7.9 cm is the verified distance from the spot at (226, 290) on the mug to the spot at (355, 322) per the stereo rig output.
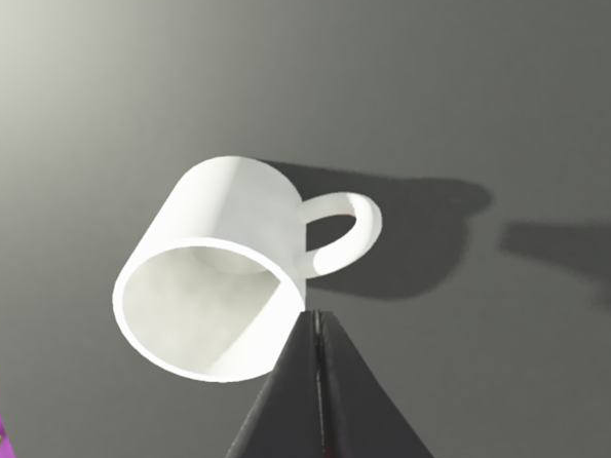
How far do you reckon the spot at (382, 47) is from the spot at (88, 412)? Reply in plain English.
The Euclidean distance from the spot at (382, 47) to the spot at (88, 412) measures 29.1 cm.

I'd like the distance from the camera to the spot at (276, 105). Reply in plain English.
The scene depth at the spot at (276, 105) is 17.2 cm.

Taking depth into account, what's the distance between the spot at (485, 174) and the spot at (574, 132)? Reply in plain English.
Taking depth into account, the spot at (485, 174) and the spot at (574, 132) are 3.8 cm apart.

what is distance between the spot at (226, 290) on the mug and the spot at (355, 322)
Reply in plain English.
Going straight from the spot at (226, 290) on the mug to the spot at (355, 322) covers 7.9 cm.

